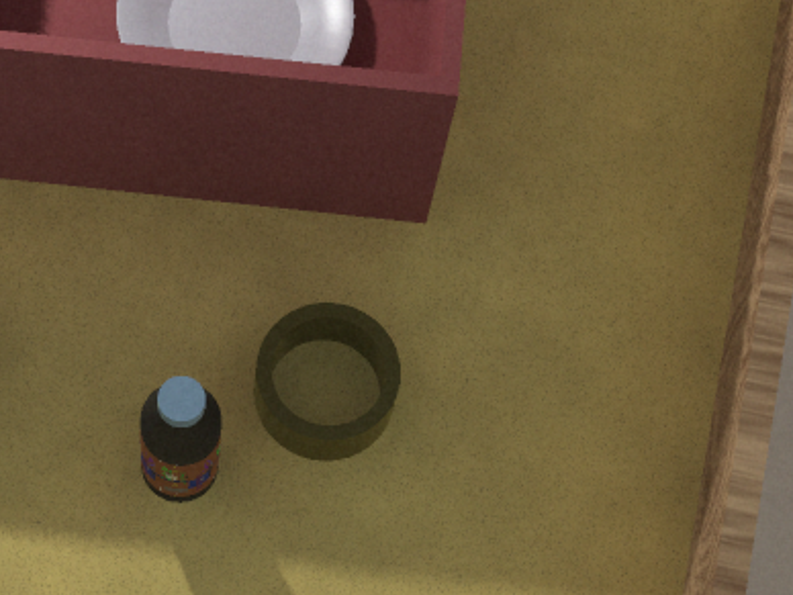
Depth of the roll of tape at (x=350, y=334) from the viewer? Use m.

1.84 meters

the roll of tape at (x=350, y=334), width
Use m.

0.09 meters

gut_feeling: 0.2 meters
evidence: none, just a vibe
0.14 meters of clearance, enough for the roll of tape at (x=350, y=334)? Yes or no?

yes

